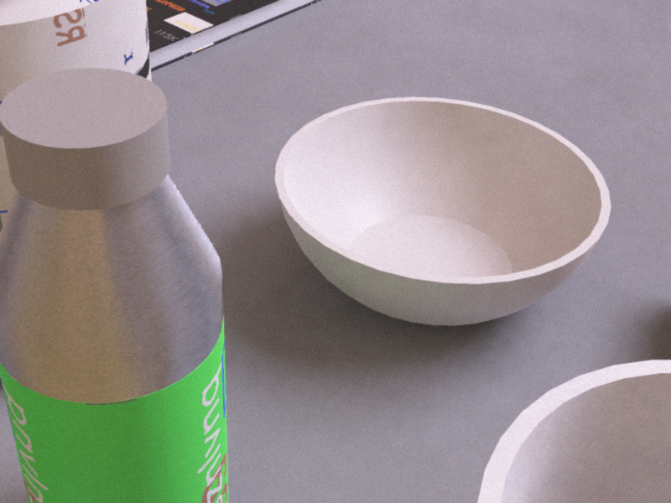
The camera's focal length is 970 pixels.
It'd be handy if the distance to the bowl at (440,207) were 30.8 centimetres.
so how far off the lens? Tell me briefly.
The bowl at (440,207) has a depth from the camera of 37.6 centimetres.
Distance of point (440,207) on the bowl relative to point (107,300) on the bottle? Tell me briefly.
From point (107,300) on the bottle to point (440,207) on the bowl it is 21.4 centimetres.
